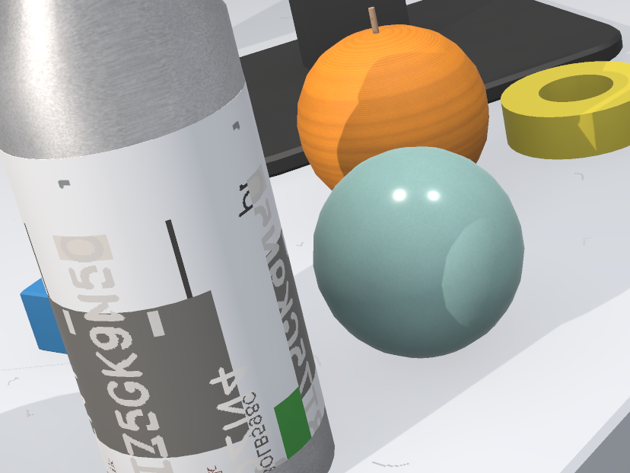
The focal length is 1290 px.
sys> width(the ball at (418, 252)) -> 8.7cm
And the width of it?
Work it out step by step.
Actual span ≈ 8.7 cm (from the question)
No estimate is needed, so the answer is 8.7 cm.
